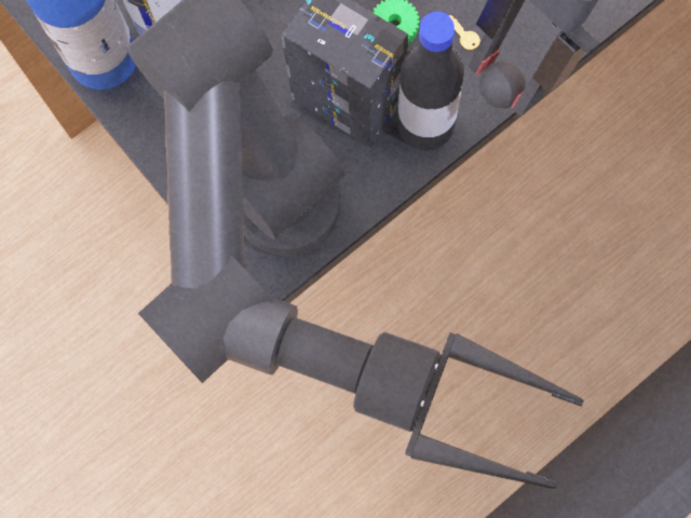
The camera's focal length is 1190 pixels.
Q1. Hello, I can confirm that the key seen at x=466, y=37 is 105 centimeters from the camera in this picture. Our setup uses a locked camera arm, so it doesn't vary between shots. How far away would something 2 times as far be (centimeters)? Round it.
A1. 210 centimeters

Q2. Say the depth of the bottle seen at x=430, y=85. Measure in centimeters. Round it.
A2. 90 centimeters

